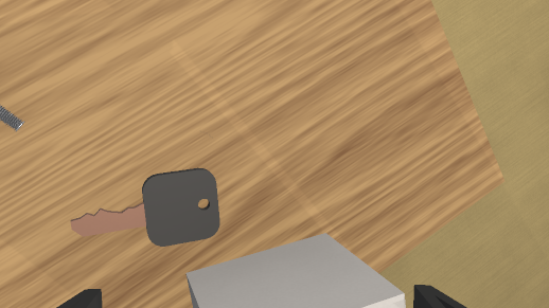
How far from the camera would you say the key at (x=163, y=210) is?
16.3 centimeters.

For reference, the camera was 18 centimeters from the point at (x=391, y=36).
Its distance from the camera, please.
18 centimeters.

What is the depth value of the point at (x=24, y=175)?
14.8 centimeters.

